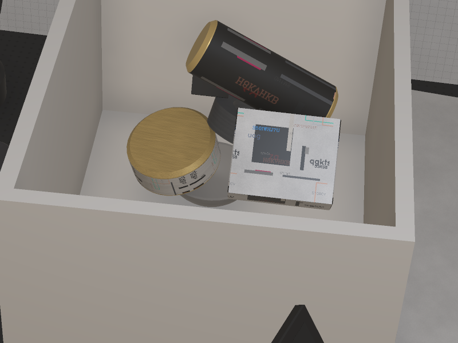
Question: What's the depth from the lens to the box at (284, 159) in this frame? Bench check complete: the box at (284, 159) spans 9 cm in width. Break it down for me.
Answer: Actual size ~ 9.0 cm (as stated)
Opposite edges: (231, 153), (336, 164)
Apparent size = sqrt((336 - 231)**2 + (164 - 153)**2) = 106 px
Focal length ~ 1310 px
Depth = focal length * actual size / apparent size = 1310 * 9.0 / 106 = 111.2 cm
